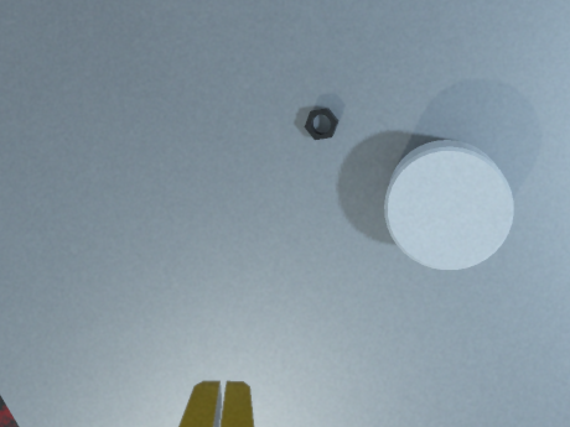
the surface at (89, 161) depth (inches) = 12.1
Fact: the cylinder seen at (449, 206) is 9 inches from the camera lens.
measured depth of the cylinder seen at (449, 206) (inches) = 9
